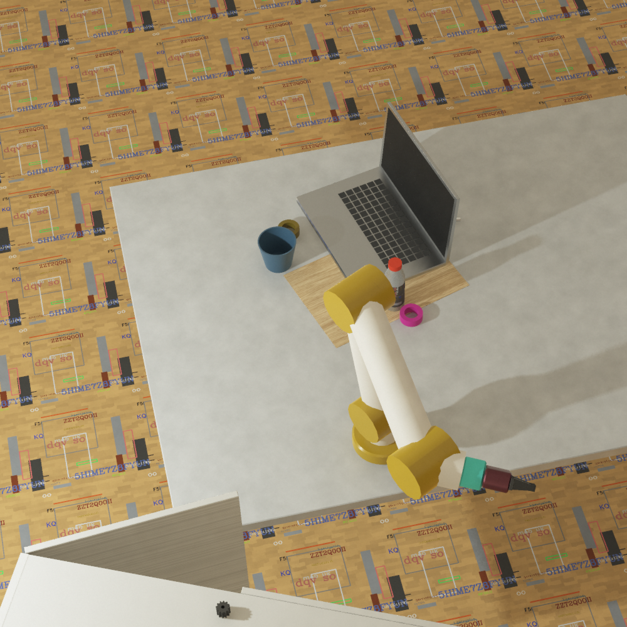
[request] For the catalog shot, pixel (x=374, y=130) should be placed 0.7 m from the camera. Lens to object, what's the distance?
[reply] 4.96 m.
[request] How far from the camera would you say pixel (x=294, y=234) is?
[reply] 3.79 m.
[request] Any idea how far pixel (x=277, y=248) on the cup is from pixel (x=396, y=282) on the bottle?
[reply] 0.33 m.
